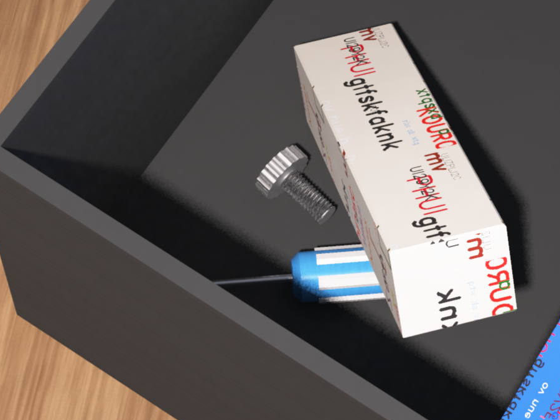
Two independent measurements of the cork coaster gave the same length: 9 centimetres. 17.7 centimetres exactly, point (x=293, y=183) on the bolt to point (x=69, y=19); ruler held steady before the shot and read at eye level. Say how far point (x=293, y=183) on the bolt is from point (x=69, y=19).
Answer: 17.7 centimetres
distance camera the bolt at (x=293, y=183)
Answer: 129.6 centimetres
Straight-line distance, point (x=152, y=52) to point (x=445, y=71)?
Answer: 21.6 centimetres
